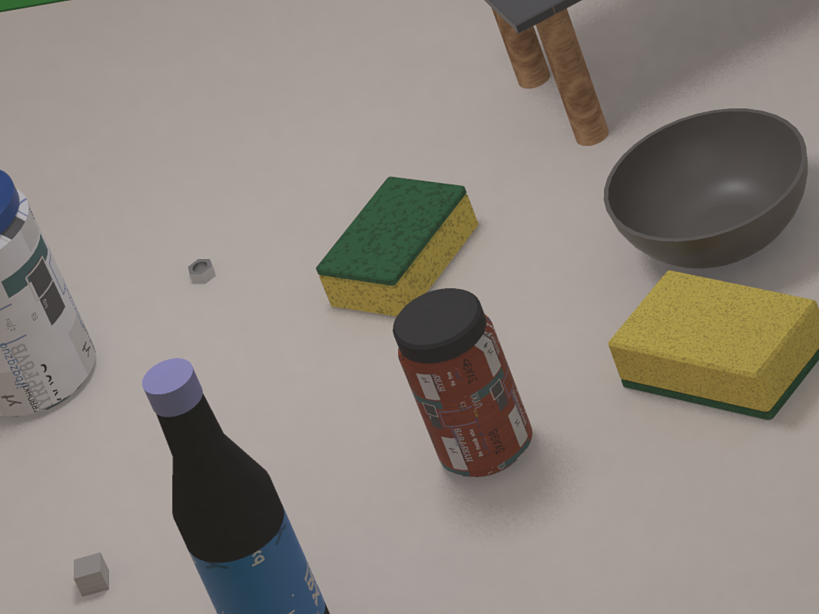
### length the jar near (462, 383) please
Estimated 0.12 m.

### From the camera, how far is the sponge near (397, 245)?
Approximately 2.53 m.

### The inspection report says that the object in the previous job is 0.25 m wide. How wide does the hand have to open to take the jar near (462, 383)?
About 0.06 m.

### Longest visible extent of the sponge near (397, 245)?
close to 0.11 m

